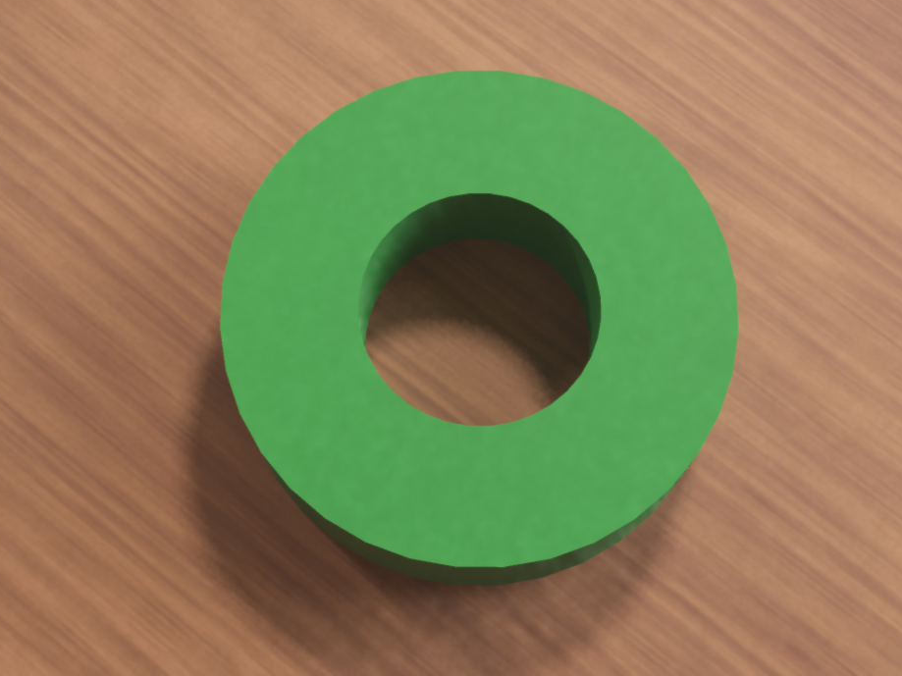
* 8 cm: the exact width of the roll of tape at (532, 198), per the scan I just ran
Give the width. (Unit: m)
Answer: 0.08
